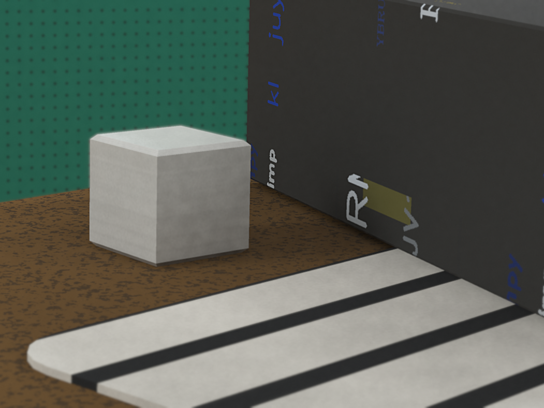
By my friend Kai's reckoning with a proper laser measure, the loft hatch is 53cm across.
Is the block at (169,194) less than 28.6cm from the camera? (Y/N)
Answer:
N
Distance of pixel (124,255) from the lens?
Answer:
41.3cm
